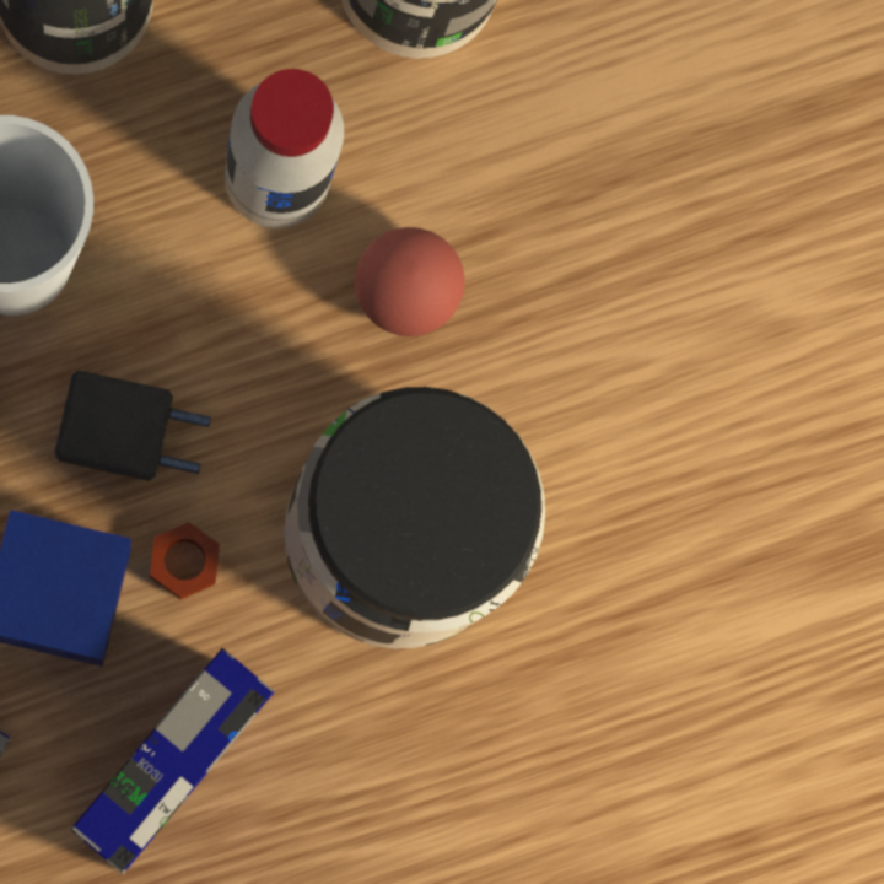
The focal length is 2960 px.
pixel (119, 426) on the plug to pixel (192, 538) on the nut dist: 5.2 centimetres
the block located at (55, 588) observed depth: 111.3 centimetres
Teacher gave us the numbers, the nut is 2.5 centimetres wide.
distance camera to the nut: 115.9 centimetres
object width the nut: 2.5 centimetres
